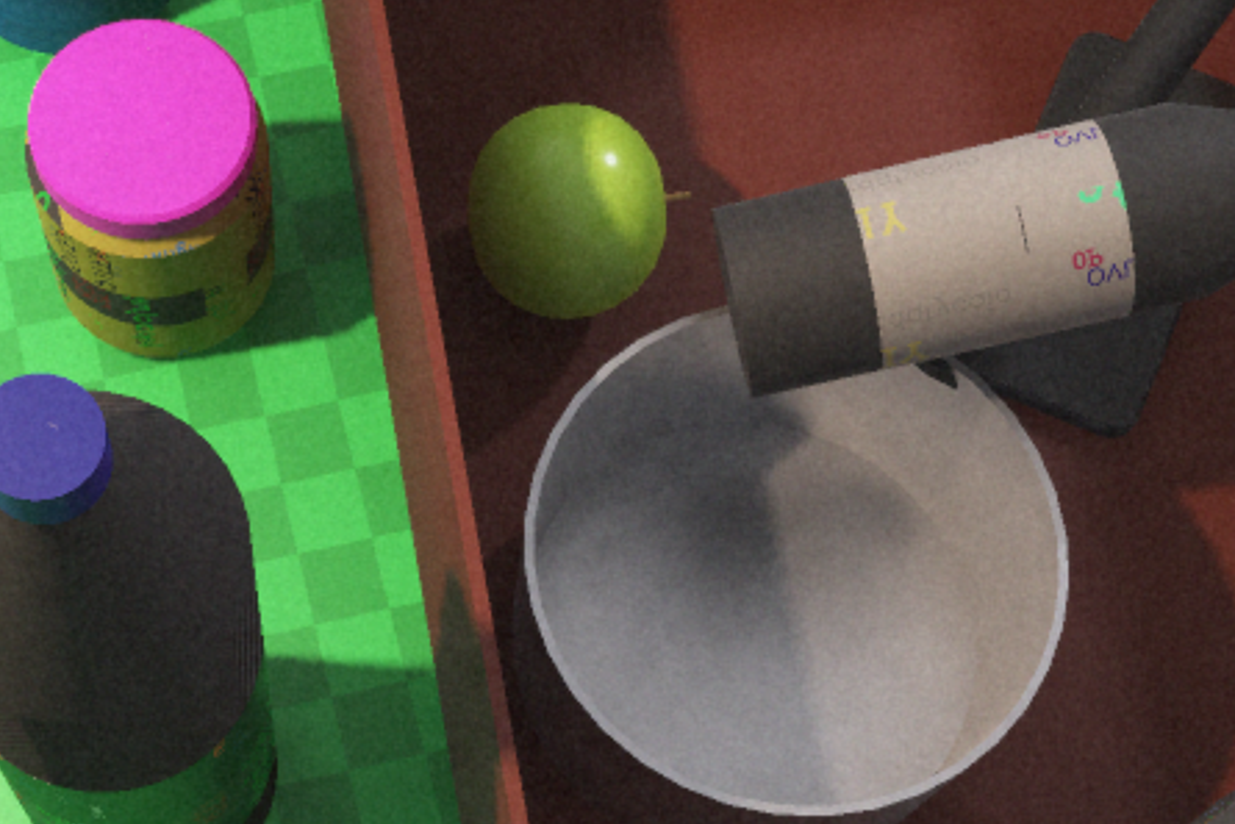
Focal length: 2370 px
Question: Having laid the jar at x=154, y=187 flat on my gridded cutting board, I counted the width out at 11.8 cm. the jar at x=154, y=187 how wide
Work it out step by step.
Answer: Real size = 11.8 cm (your figure)
Answer: 11.8 cm
